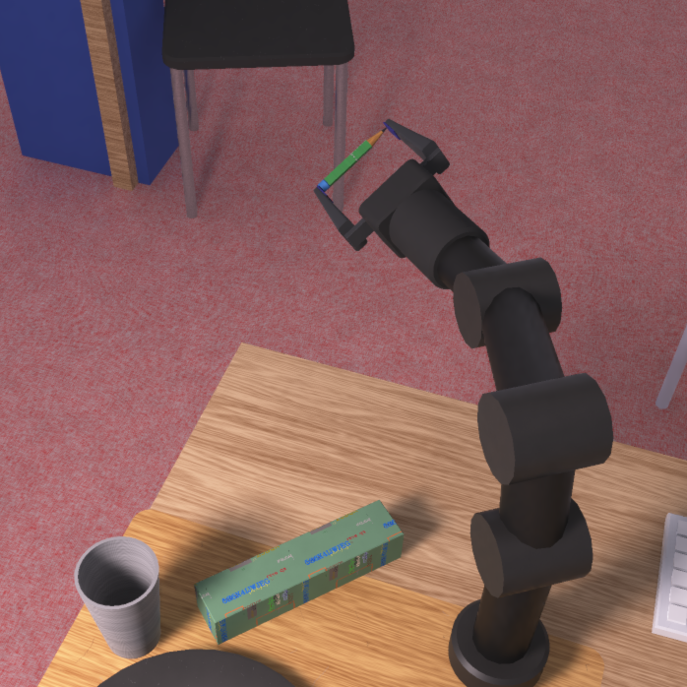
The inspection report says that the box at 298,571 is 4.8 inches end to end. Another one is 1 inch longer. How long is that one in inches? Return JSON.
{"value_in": 5.8}
